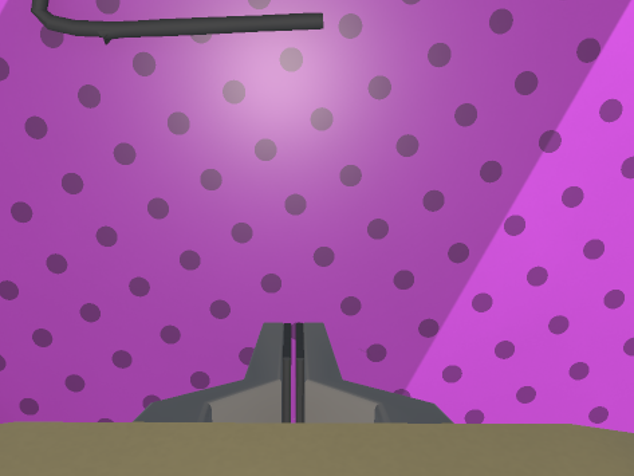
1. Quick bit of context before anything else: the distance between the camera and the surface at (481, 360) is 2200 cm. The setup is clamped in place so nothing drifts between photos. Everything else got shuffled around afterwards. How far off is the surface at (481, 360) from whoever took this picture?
About 18.6 cm, going by the photo. Is 2200 cm a typo?
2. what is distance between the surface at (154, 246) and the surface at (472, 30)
11.8 cm
